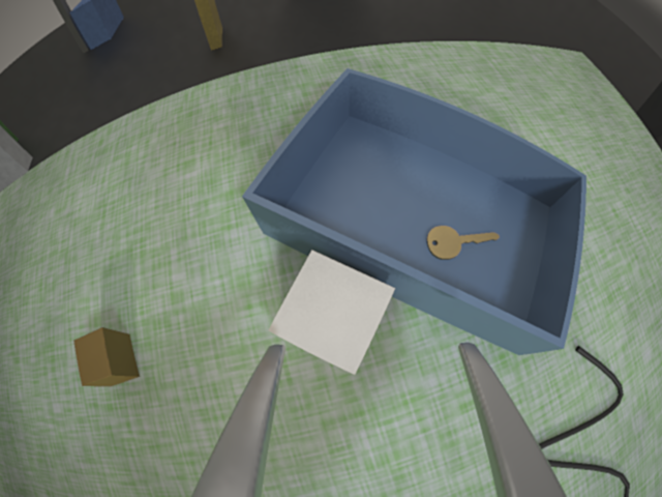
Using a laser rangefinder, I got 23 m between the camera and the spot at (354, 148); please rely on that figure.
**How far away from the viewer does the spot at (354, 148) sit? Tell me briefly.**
It looks closer to 22.6 centimetres, so I'd double-check that 23 m.

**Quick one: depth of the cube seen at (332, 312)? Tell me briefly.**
The camera is 14.1 centimetres from the cube seen at (332, 312).

